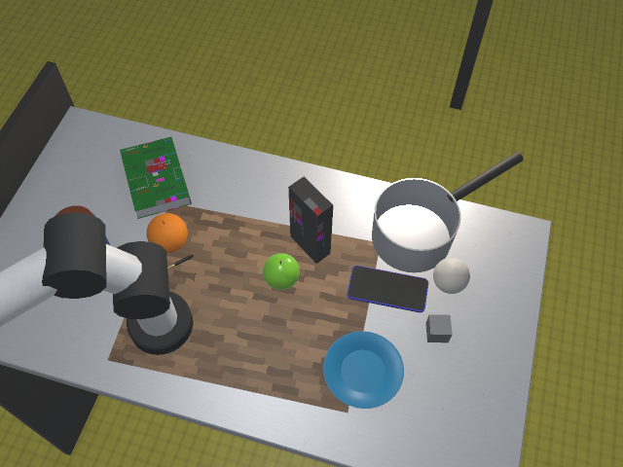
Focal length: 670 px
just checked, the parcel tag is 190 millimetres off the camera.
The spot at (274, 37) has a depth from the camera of 3027 millimetres.
